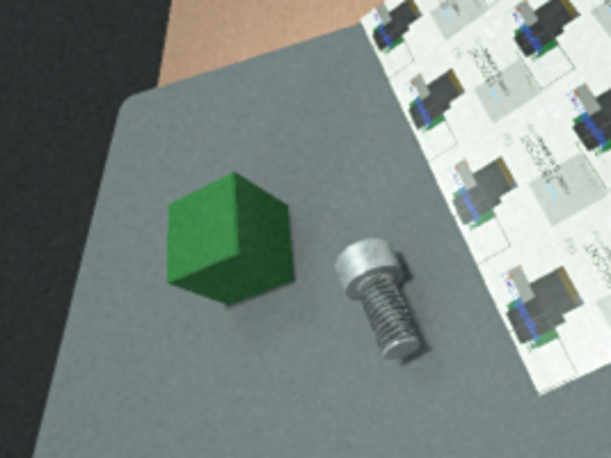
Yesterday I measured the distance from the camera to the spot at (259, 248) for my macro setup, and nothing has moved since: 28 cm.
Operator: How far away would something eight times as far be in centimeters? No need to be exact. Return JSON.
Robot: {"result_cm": 224}
